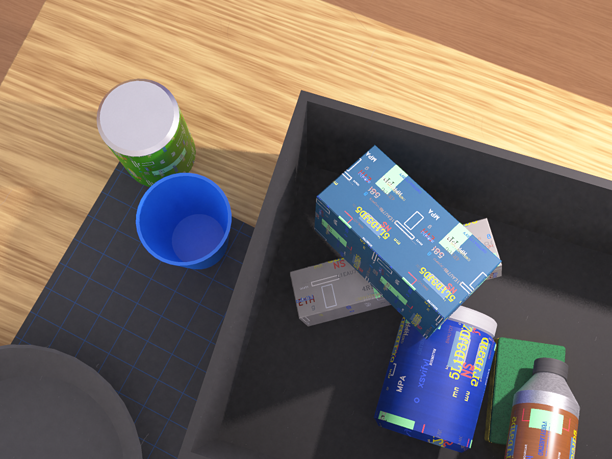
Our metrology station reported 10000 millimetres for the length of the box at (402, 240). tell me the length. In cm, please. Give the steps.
10000 millimetres can't be right, so I'll go by the picture.
Depth ~ 57.6 cm
Edges: (338, 177), (464, 301)
Apparent span = sqrt((464 - 338)**2 + (301 - 177)**2) = 177 px
Focal length ~ 730 px
Actual span = depth * apparent span / focal length = 57.6 * 177 / 730 = 14.0 cm
